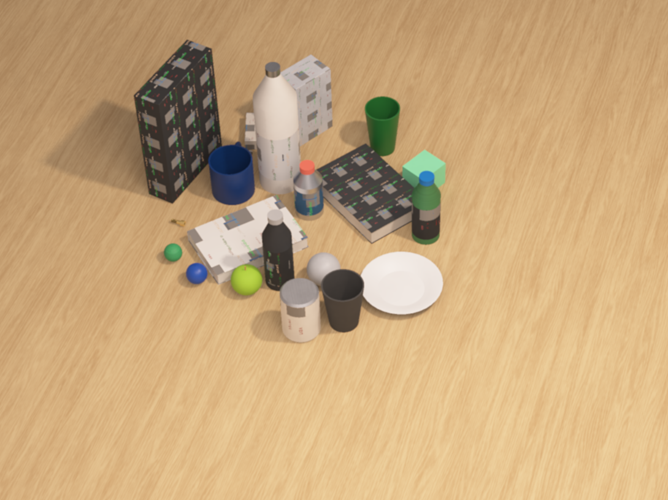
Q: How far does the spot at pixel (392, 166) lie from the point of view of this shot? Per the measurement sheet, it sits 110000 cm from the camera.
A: It looks closer to 356 cm, so I'd double-check that 110000 cm.
